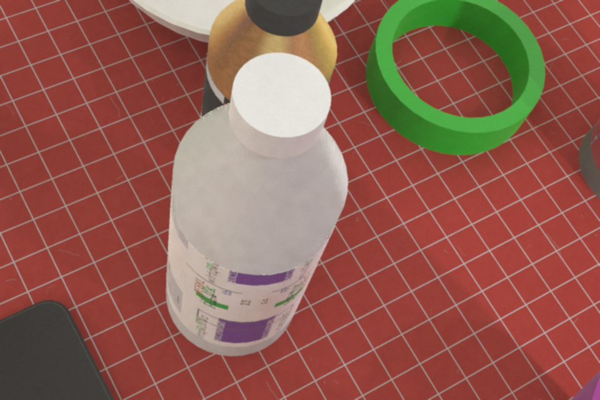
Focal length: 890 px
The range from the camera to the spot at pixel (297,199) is 292 millimetres.
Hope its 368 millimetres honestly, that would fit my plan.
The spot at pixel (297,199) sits 292 millimetres from the camera.
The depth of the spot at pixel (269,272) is 317 millimetres.
